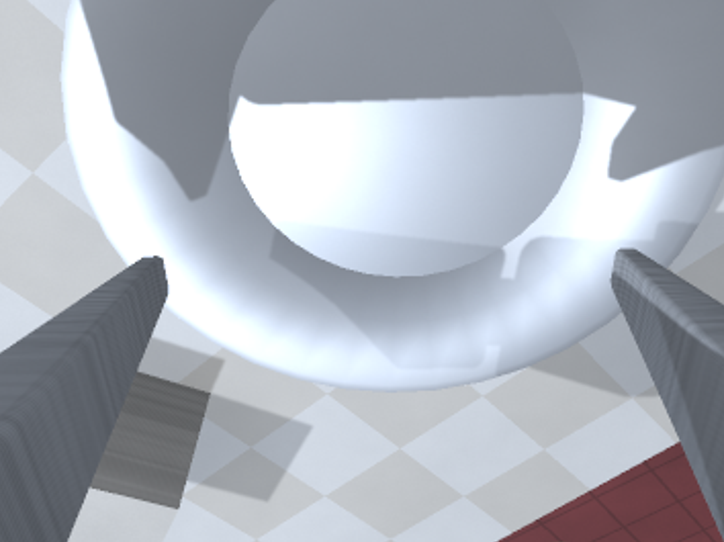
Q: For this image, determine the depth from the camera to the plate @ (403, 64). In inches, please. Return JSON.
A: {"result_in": 6.1}
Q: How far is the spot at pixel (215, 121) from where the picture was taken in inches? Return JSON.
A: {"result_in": 6.4}
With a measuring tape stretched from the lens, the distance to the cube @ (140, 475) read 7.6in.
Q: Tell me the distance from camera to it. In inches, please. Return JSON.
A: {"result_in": 7.6}
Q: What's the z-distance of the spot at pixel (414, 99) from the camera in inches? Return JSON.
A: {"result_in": 6.3}
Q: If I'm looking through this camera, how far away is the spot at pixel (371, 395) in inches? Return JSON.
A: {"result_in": 9}
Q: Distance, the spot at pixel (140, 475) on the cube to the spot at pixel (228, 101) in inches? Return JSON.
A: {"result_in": 4.3}
